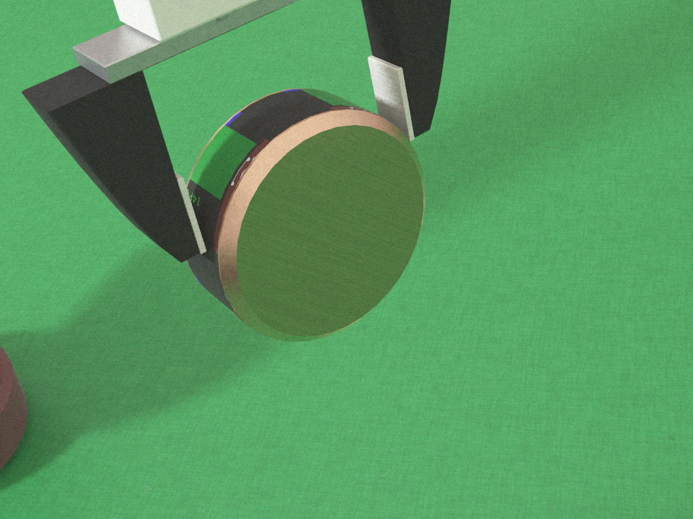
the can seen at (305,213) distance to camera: 14.3 inches.
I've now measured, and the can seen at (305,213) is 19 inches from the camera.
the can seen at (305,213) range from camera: 19 inches.
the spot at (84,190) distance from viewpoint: 43.1 inches.
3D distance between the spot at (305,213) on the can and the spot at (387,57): 3.3 inches.
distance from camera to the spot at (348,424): 30.9 inches.
